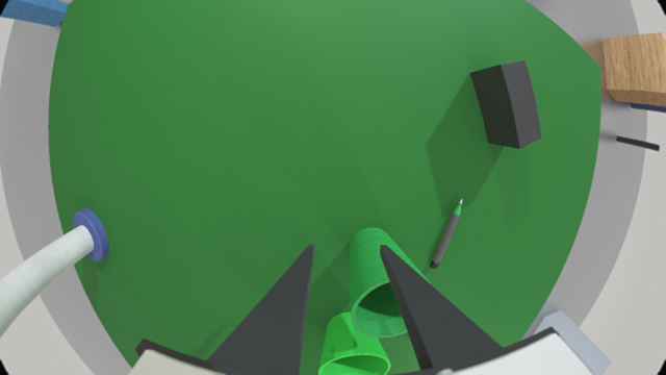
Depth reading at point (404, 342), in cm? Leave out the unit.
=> 31.1
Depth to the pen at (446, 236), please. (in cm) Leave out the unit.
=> 25
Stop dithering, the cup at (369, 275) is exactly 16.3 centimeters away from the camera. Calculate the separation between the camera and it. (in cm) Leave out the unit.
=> 16.3
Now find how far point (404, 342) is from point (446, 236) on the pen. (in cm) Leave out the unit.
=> 20.5
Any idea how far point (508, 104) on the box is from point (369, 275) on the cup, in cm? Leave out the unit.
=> 20.5
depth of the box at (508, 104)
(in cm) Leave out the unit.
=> 17.2
